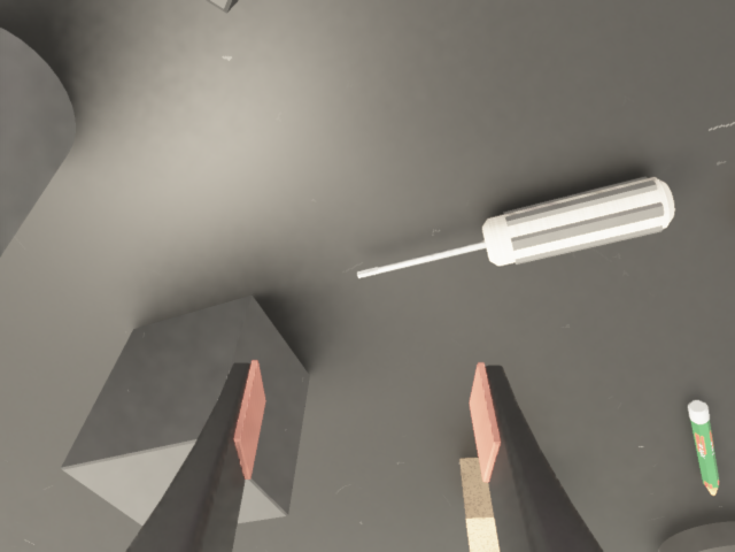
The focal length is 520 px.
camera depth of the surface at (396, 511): 41 centimetres
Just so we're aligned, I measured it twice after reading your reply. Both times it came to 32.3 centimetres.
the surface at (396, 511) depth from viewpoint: 32.3 centimetres
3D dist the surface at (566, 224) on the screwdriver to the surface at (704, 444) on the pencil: 16.5 centimetres
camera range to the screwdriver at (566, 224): 16.4 centimetres
